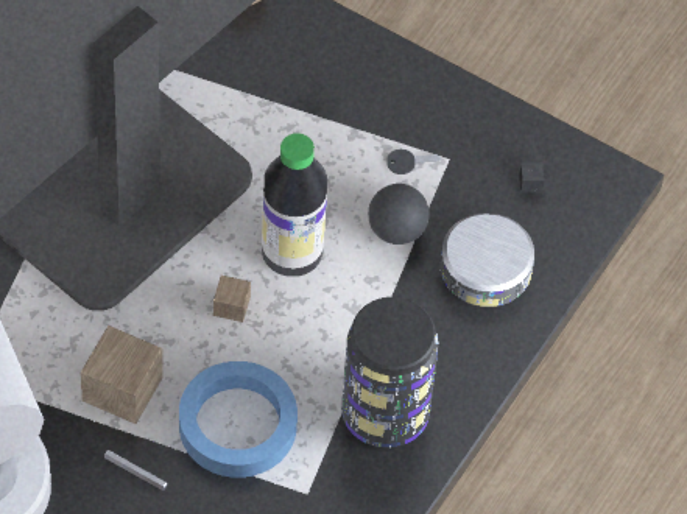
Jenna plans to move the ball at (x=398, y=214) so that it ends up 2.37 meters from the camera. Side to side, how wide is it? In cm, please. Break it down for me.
Depth ≈ 313.2 cm
Opposite edges: (368, 214), (429, 214)
Apparent size = 429 - 368 = 61 px
Focal length ≈ 3400 px
Actual size = depth * apparent size / focal length = 313.2 * 61 / 3400 = 5.6 cm
